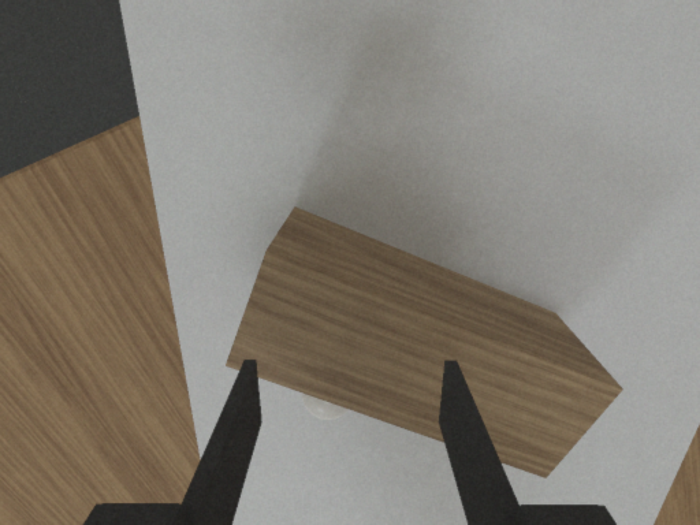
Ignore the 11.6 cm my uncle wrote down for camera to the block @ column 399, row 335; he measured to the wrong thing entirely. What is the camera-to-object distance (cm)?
About 14.1 cm from the camera.
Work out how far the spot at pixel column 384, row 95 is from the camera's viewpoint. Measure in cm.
Maybe 16.4 cm.
